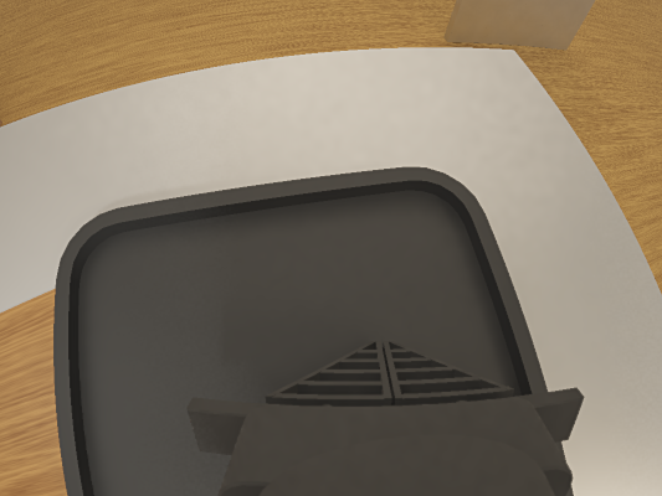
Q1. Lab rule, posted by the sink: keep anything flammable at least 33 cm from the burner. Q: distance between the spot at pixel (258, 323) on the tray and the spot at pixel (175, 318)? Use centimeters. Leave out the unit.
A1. 3

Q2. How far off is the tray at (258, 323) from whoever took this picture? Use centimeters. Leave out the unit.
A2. 15

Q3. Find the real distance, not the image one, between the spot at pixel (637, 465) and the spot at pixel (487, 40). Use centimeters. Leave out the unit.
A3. 161

